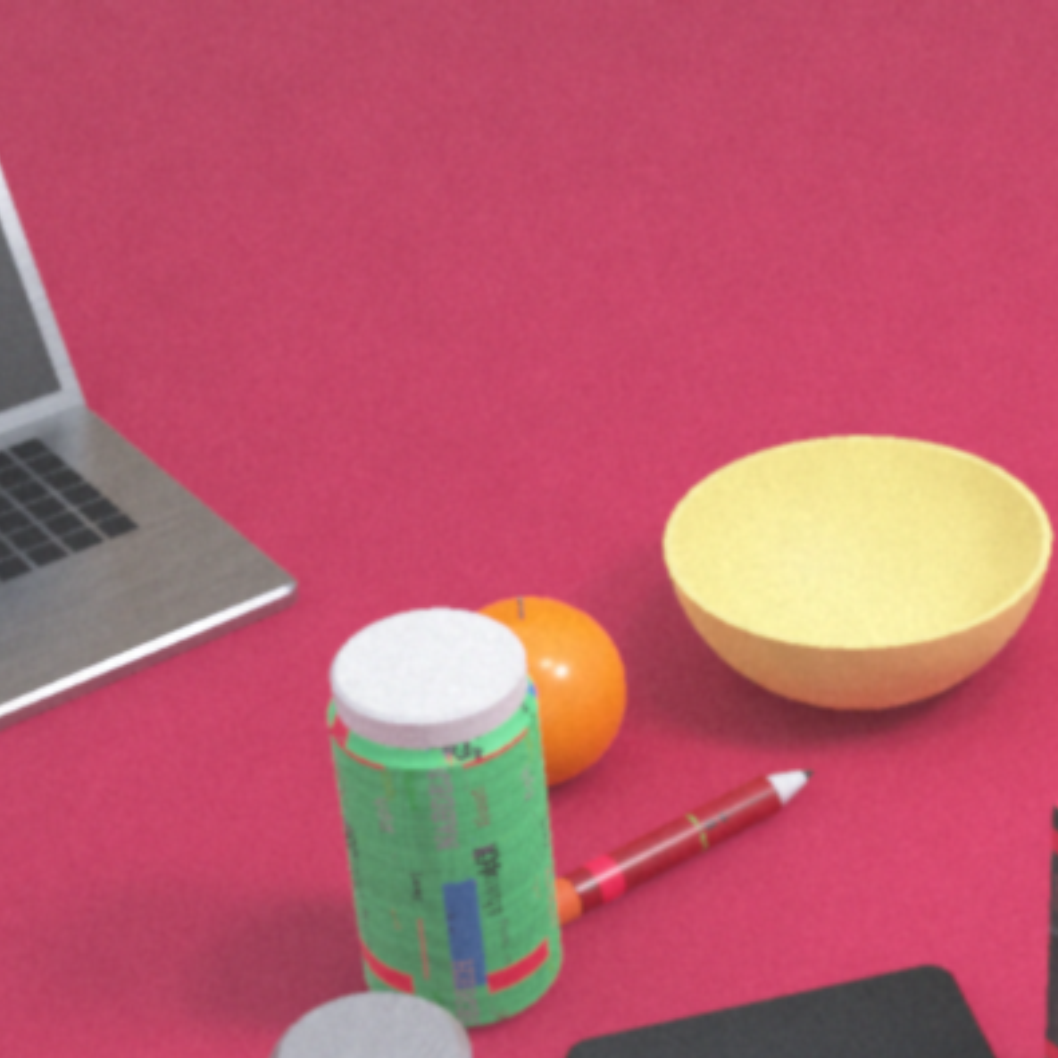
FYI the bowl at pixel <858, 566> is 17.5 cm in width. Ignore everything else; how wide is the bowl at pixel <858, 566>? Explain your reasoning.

Actual span = 17.5 cm (as stated)
No estimate is needed, so the answer is 17.5 cm.
